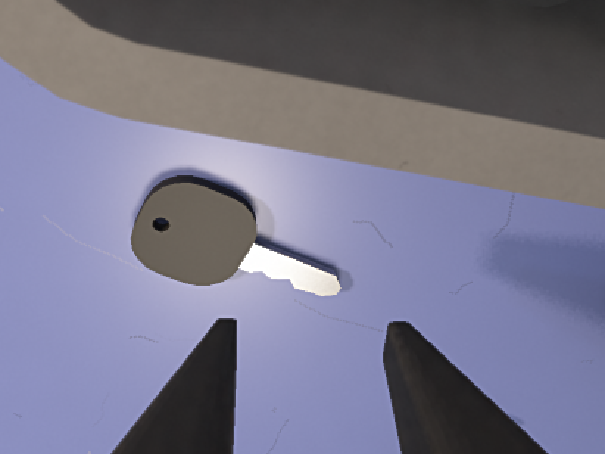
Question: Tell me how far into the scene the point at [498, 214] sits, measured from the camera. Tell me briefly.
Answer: About 5.7 in.

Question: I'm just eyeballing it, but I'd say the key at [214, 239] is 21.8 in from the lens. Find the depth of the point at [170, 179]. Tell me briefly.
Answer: That's 5.1 in.

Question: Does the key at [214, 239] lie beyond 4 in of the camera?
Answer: Yes

